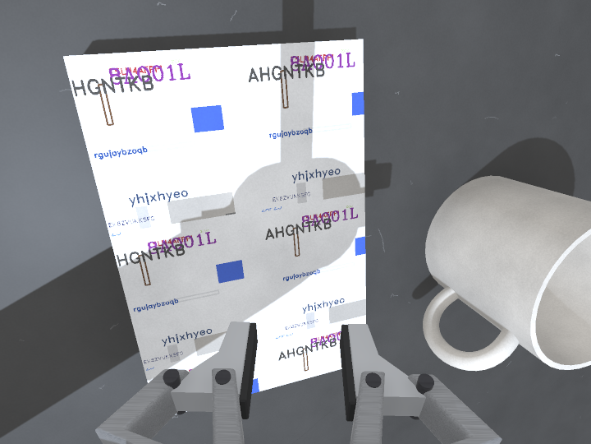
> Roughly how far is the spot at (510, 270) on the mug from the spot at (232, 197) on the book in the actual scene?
14.5 cm
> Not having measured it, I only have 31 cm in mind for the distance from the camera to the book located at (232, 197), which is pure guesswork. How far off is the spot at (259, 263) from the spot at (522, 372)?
27.7 cm
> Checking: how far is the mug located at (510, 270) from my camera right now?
19.8 cm
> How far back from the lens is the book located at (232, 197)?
18.7 cm
